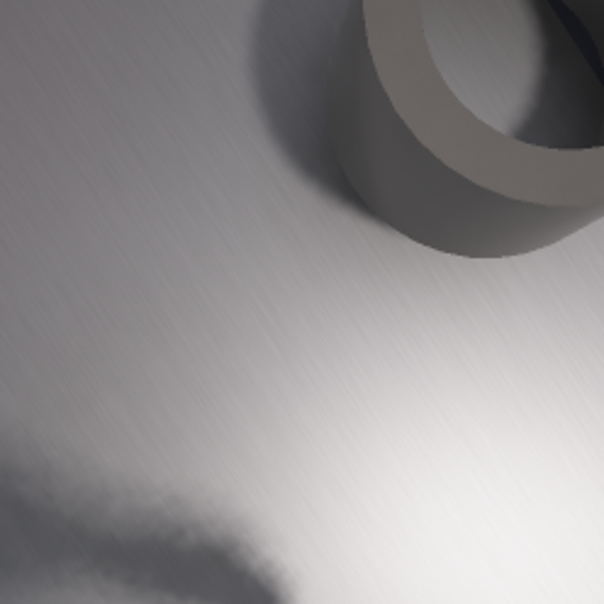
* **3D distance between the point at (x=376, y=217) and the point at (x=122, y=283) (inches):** 3.3
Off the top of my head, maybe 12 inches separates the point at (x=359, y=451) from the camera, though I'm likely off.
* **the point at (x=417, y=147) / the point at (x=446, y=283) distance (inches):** 2.2
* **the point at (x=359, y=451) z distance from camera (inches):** 8.6
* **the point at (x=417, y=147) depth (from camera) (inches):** 7.5
